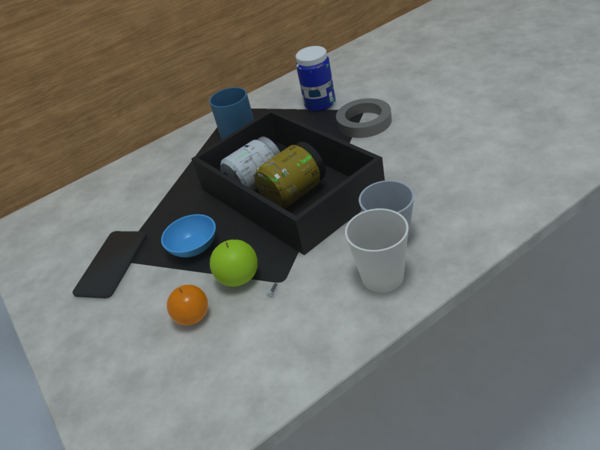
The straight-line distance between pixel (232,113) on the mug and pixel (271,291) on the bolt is 46.1 centimetres.
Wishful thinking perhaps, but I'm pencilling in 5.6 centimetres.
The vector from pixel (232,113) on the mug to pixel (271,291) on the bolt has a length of 46.1 centimetres.
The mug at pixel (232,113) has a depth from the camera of 119.4 centimetres.
